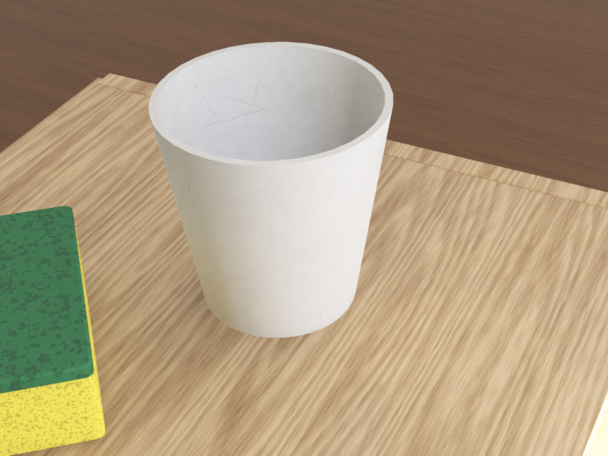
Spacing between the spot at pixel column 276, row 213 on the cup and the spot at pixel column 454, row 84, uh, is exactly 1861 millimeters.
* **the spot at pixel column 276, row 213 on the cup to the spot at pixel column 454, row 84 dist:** 1861 millimeters.
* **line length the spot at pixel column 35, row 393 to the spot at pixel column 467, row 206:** 267 millimeters.
